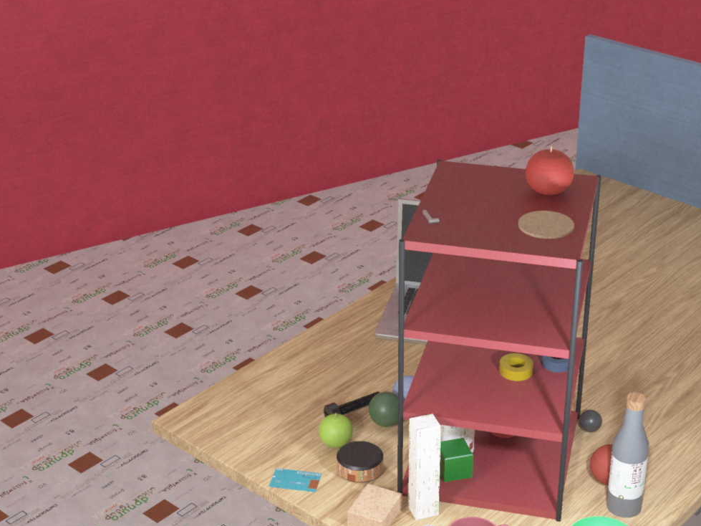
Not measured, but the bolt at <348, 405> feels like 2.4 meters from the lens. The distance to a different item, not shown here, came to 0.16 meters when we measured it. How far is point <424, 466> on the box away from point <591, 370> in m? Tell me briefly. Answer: About 0.59 meters.
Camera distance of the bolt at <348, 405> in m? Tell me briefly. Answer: Somewhere near 2.58 meters.
